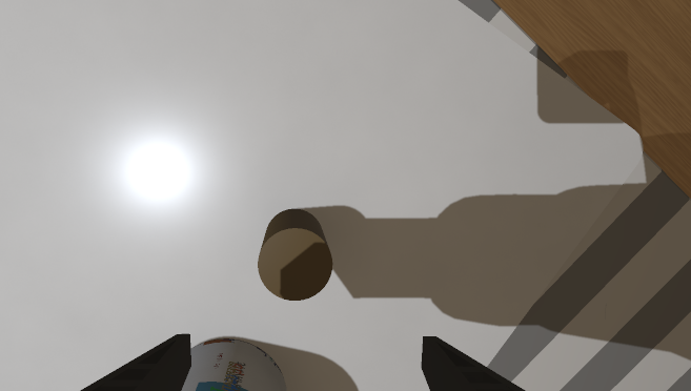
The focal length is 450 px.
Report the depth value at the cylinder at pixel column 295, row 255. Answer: approximately 20.3 centimeters
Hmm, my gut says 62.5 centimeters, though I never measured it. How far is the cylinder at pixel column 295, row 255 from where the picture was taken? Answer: approximately 20.3 centimeters
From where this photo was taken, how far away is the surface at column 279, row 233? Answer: approximately 20.1 centimeters
